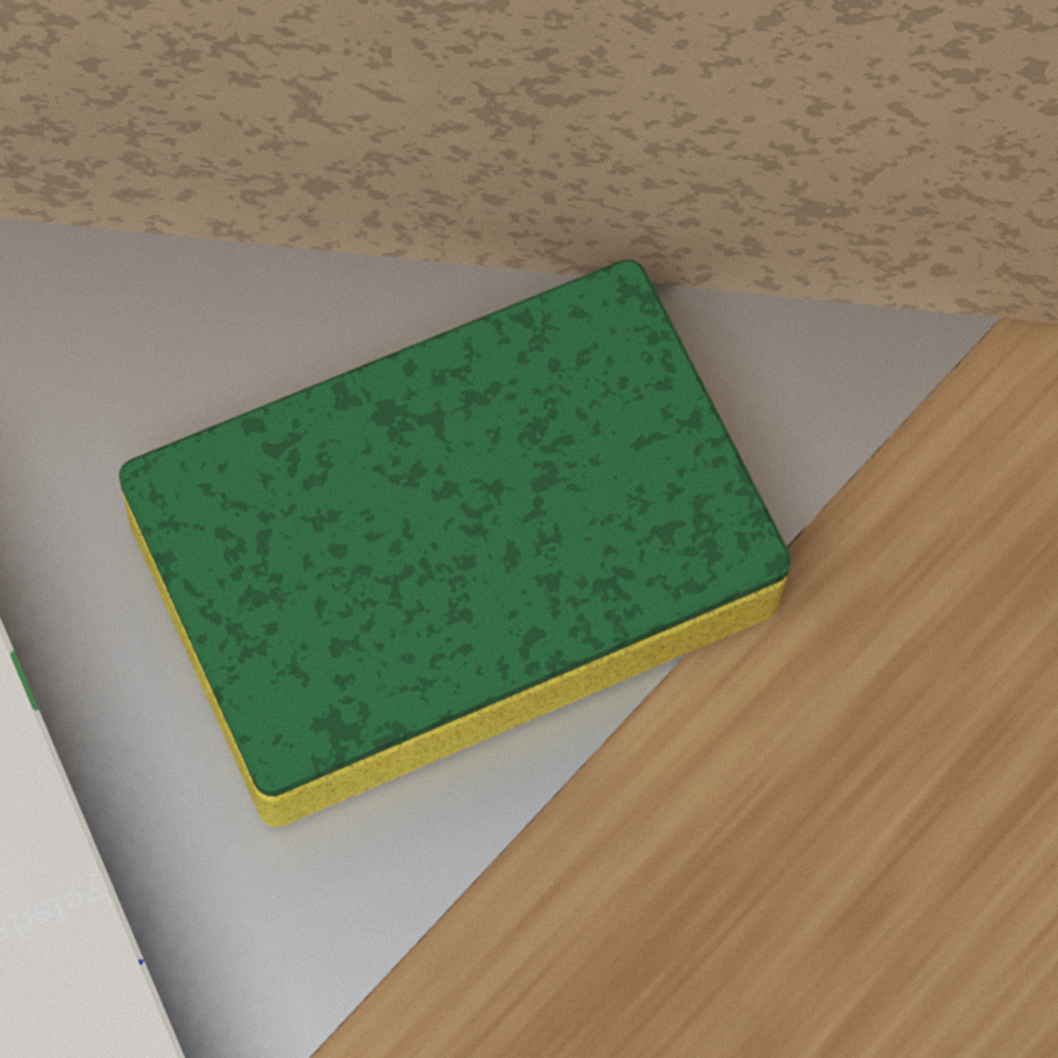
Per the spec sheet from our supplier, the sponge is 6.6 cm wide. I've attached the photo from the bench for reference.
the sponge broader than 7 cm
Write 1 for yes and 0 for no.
0
